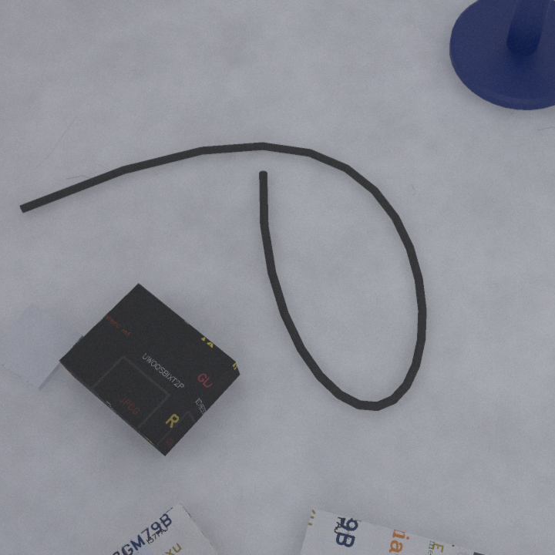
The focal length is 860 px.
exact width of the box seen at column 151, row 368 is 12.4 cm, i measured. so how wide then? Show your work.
Real span = 12.4 cm (as stated)
There's nothing to calculate: the width is 12.4 cm.
